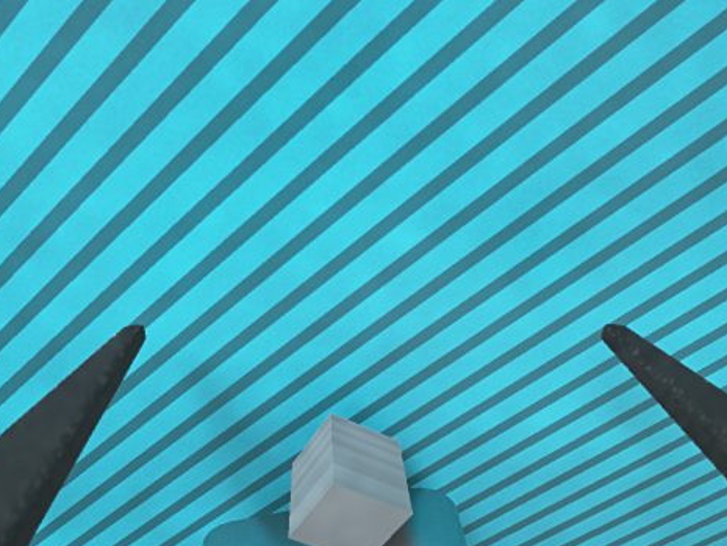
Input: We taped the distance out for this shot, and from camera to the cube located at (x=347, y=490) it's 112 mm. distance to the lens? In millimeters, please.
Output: 112 mm
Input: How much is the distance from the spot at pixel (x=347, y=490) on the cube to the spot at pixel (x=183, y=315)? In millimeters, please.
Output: around 54 mm
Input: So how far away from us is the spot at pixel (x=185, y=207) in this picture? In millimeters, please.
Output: around 99 mm
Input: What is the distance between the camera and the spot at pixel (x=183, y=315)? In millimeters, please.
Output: around 111 mm
